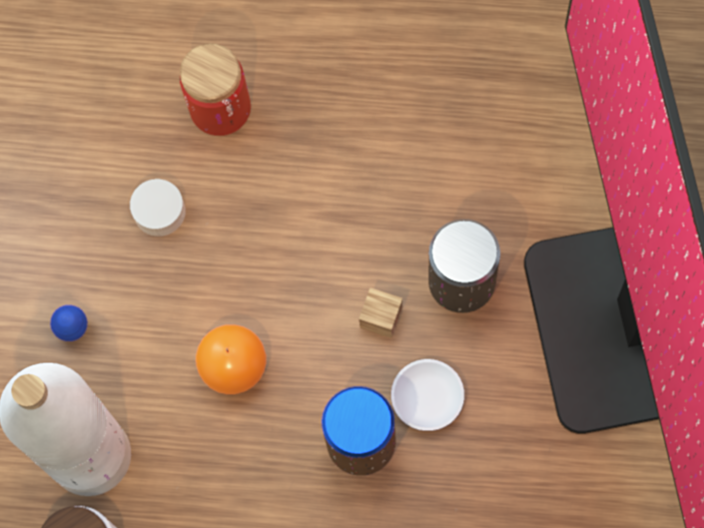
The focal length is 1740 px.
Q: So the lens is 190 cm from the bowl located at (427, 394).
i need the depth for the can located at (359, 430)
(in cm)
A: 178 cm
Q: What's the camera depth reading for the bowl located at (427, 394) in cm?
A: 190 cm
